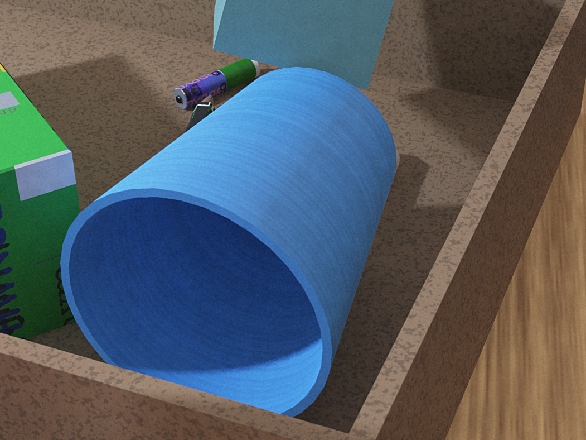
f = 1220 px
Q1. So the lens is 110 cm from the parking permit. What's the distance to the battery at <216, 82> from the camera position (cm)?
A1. I'd say 55.9 cm.

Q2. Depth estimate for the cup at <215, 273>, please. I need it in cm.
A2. It's roughly 43.6 cm from the lens.

